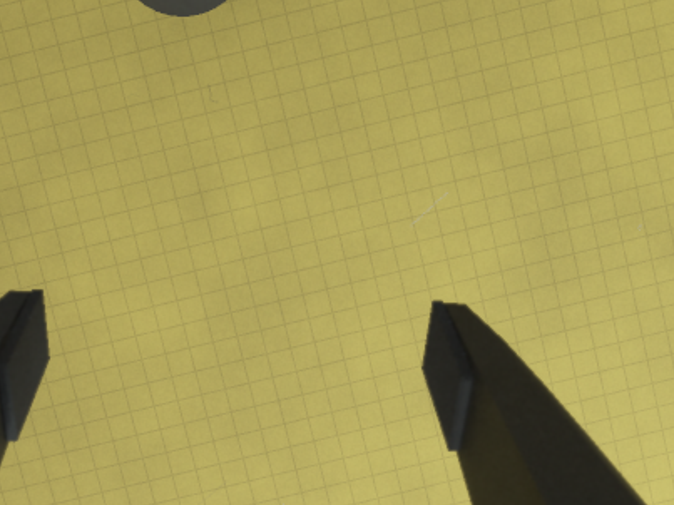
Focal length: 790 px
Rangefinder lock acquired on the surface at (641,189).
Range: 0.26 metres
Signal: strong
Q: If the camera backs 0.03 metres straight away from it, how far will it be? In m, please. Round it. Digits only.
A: 0.29
